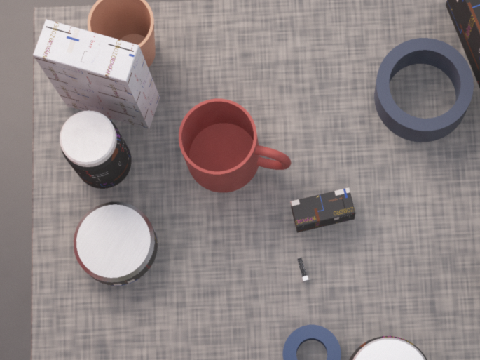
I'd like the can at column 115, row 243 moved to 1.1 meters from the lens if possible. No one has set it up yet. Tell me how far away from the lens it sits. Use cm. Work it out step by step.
Actual span ~ 8.8 cm
Endpoints: (86, 214), (145, 273)
Apparent span = sqrt((145 - 86)**2 + (273 - 214)**2) = 83 px
Focal length ~ 1280 px
Distance from the camera = focal length * actual span / apparent span = 1280 * 8.8 / 83 = 135.7 cm
